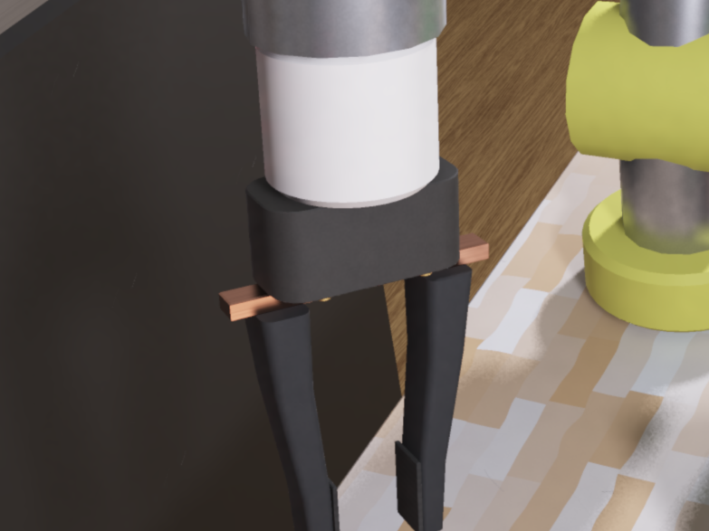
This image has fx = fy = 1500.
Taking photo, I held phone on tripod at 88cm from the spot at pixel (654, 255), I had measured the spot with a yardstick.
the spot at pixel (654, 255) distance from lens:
88cm
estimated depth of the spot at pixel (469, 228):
298.6cm
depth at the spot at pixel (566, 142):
320.7cm
